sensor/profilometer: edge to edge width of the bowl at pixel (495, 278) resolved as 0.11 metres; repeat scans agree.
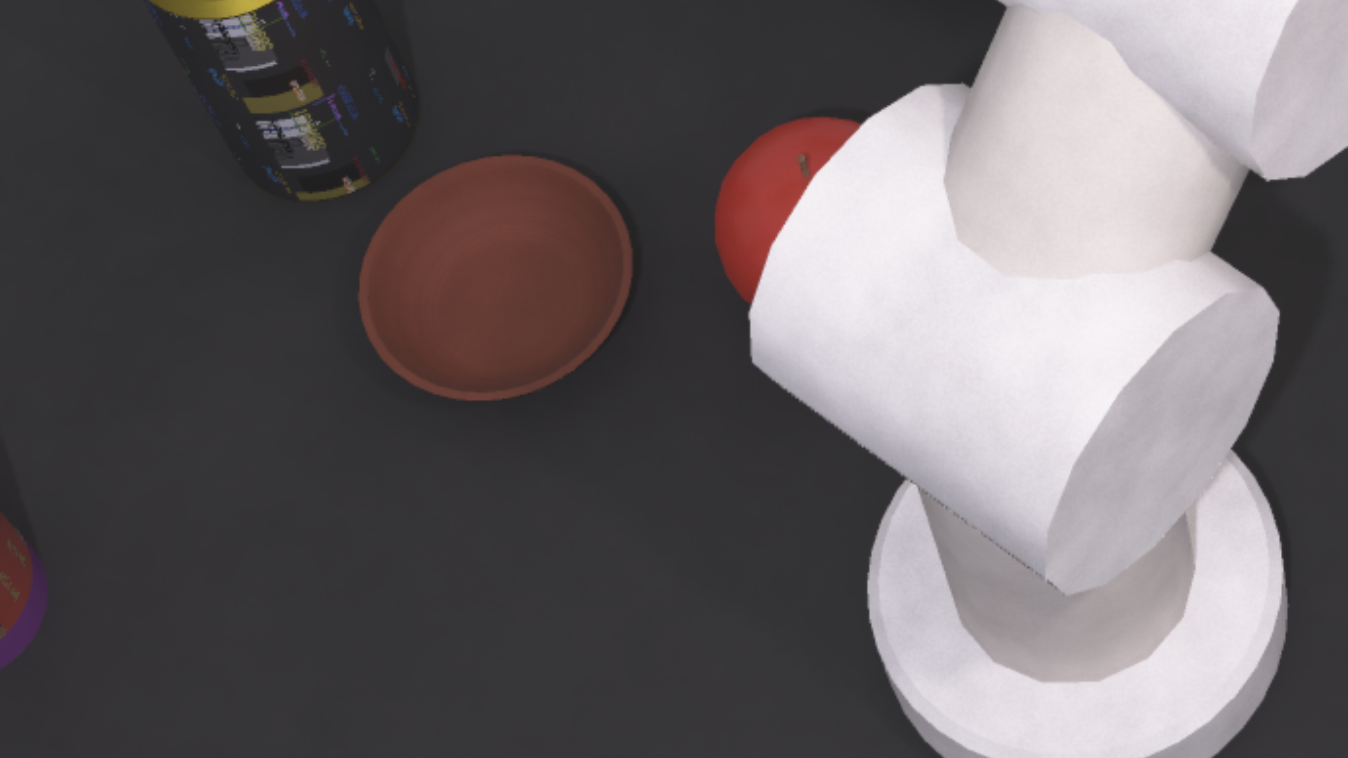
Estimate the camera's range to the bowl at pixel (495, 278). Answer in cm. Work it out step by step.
Physical size: about 11.0 cm (from the question)
Edges: (360, 277), (630, 277)
Apparent size = 630 - 360 = 270 px
Focal length: about 3920 px
Distance = focal length * physical size / apparent size = 3920 * 11.0 / 270 = 159.7 cm
